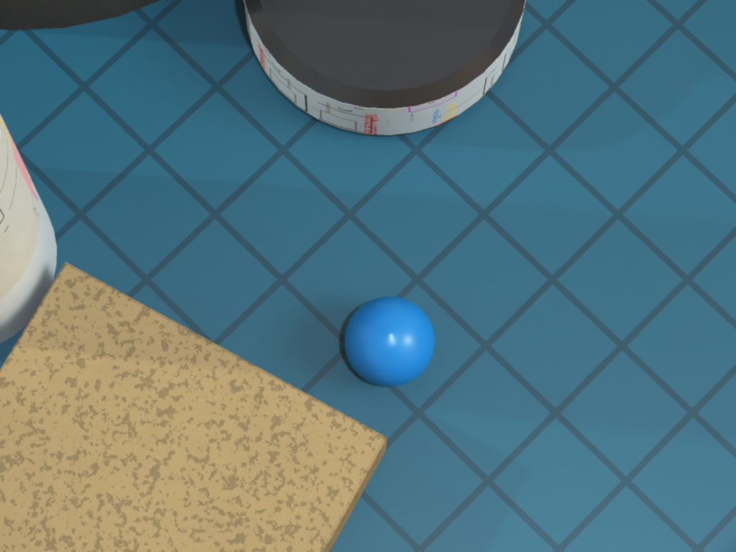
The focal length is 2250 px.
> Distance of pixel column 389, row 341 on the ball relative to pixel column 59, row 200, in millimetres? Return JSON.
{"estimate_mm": 114}
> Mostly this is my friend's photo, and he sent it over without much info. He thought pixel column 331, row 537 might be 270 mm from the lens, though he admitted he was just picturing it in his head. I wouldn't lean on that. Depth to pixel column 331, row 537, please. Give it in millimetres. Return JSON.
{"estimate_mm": 631}
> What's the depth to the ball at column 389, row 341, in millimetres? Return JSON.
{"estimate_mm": 642}
